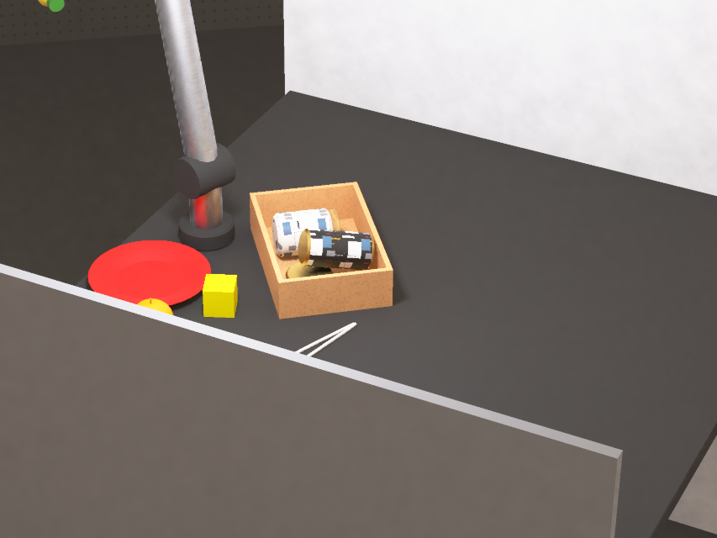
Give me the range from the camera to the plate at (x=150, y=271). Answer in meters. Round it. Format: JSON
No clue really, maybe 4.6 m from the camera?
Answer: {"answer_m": 3.7}
